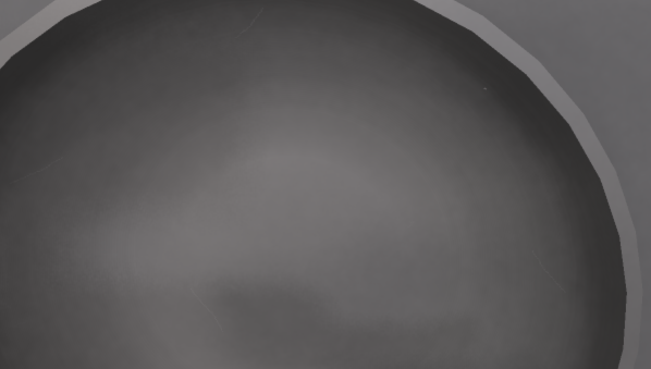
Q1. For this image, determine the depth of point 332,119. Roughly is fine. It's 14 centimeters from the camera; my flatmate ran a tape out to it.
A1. That's 14 centimeters.

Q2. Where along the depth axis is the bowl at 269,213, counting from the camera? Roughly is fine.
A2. That's 15 centimeters.

